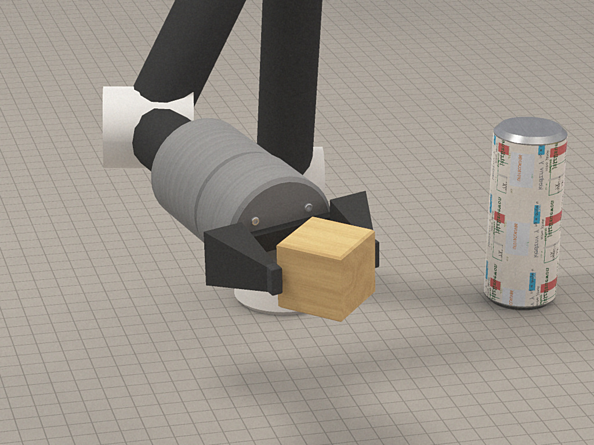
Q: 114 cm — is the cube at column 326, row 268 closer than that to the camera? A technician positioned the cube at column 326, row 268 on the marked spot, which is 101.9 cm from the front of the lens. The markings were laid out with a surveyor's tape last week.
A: Yes
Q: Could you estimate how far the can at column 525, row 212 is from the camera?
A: 136.8 cm
